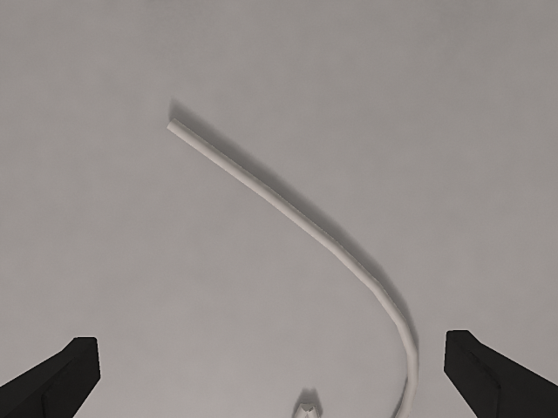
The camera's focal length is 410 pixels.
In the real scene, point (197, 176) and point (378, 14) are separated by 10 centimetres, point to point.
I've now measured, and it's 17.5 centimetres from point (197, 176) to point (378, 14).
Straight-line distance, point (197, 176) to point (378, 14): 17.5 centimetres.
